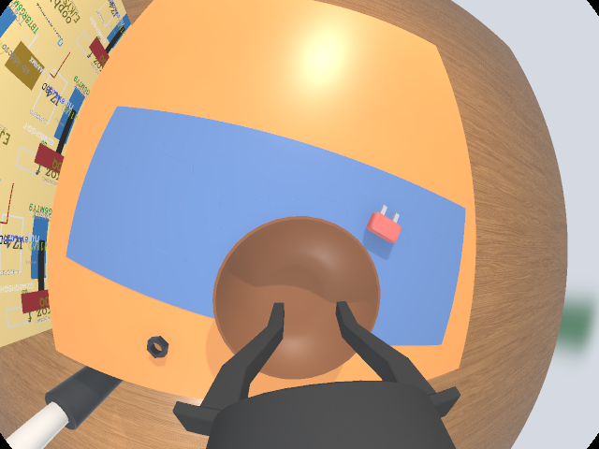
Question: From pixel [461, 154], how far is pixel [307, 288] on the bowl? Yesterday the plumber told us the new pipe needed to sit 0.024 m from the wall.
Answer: approx. 0.387 m

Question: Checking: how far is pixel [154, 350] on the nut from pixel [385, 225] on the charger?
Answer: approx. 0.343 m

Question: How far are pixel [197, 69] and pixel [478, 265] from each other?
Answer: approx. 1.727 m

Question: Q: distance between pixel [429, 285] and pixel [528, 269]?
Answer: approx. 2.272 m

